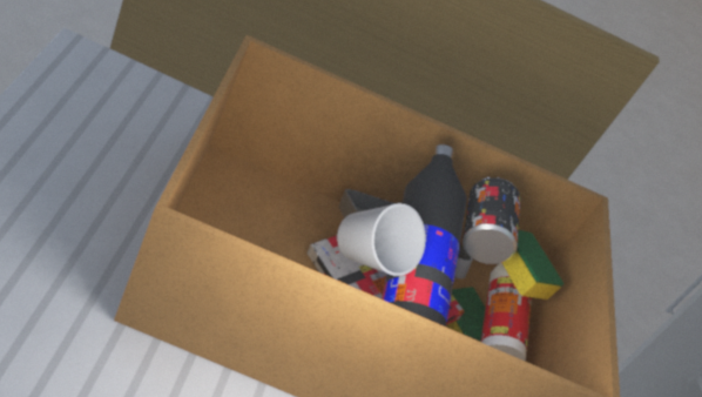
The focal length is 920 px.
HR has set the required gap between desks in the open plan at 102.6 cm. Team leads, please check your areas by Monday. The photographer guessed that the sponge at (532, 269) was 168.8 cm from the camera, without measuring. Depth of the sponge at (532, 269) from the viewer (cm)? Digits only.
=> 131.8
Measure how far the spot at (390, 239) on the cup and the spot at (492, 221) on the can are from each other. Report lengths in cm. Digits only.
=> 15
